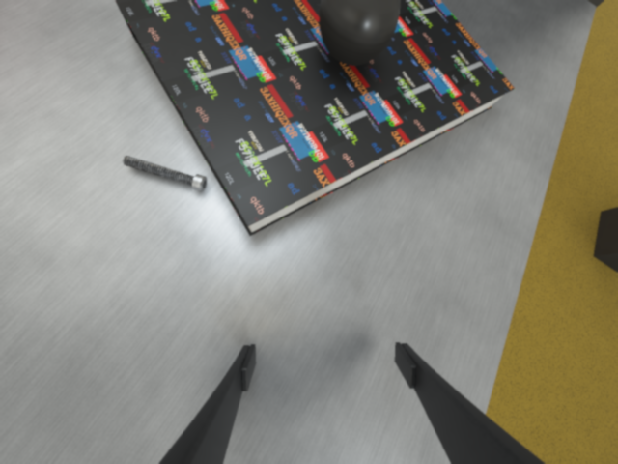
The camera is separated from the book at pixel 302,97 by 14.7 cm.
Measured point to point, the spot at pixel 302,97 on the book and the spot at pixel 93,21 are 14.9 cm apart.
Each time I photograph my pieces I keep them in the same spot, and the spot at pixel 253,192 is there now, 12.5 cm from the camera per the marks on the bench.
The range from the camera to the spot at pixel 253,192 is 12.5 cm.
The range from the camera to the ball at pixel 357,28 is 12.8 cm.
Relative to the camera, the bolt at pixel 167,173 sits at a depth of 13.3 cm.
